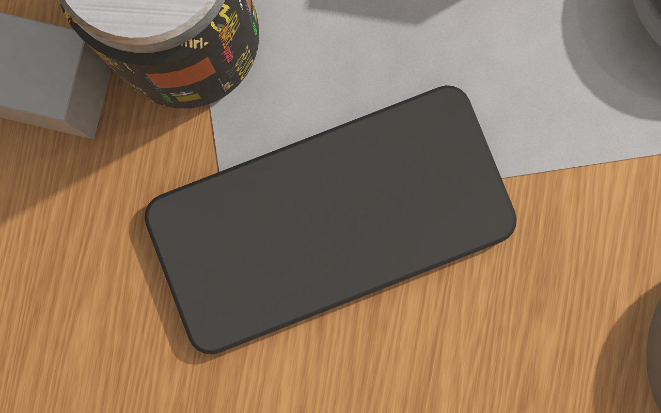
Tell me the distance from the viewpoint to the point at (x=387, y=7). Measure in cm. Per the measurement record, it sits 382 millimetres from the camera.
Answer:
38.2cm
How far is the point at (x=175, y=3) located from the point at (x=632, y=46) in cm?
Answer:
about 19.4cm
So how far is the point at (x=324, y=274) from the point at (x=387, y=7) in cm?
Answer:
about 11cm
